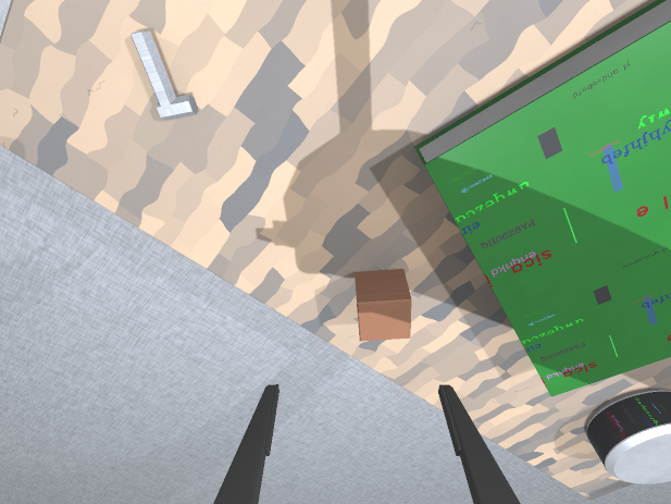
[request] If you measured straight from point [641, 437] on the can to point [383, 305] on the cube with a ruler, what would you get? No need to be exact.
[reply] 24 cm
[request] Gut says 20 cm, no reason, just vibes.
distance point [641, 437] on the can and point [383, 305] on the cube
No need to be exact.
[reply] I'd say 24 cm.
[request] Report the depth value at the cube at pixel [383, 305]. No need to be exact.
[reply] Maybe 21 cm.
